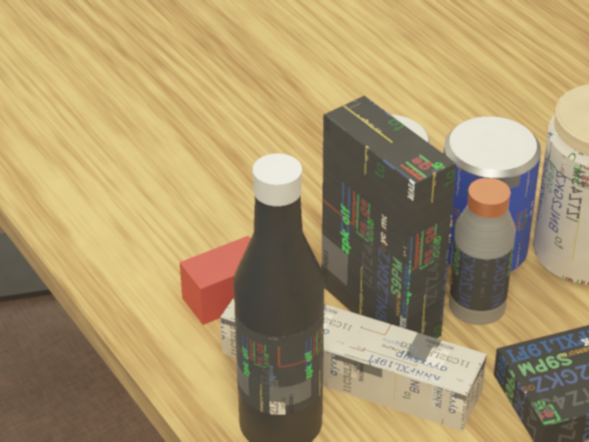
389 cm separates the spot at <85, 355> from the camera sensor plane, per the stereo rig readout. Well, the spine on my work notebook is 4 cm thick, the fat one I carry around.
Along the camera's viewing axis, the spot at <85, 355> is 389 cm out.
